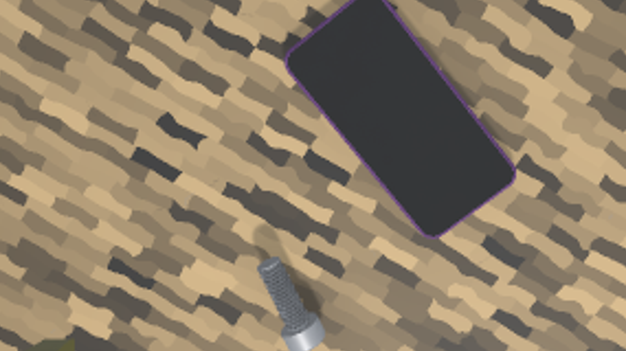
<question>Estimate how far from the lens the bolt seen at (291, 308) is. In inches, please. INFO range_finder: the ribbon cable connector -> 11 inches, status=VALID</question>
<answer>Approx. 16.3 inches</answer>
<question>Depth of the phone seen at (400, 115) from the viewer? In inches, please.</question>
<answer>Approx. 15.2 inches</answer>
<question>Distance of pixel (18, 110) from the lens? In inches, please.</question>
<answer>Approx. 16.3 inches</answer>
